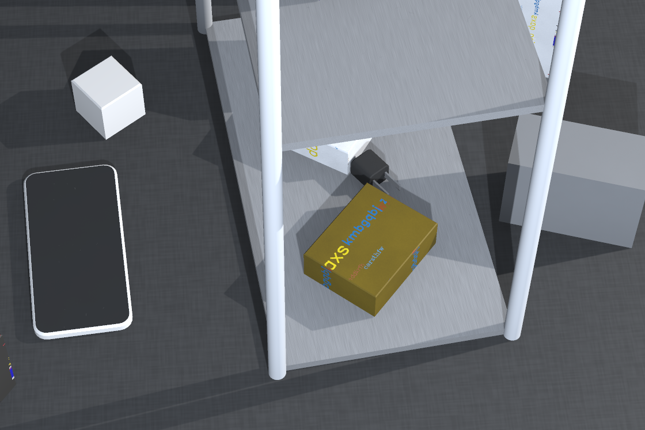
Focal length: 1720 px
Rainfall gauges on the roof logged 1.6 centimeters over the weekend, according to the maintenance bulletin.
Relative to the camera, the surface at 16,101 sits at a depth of 143.6 centimeters.
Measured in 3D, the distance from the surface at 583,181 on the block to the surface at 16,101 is 47.8 centimeters.
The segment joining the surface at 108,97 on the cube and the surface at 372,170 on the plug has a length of 22.2 centimeters.
